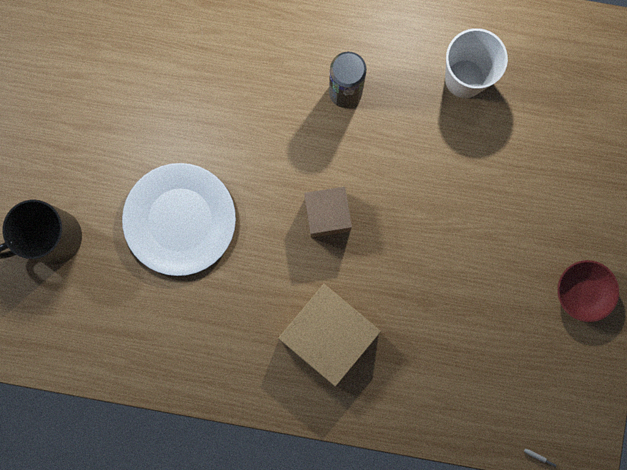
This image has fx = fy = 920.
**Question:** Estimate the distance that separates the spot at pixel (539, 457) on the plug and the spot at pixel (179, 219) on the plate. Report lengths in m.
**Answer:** 0.66 m

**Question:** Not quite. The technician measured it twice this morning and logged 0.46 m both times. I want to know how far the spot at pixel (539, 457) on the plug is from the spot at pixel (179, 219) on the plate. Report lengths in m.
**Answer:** 0.46 m

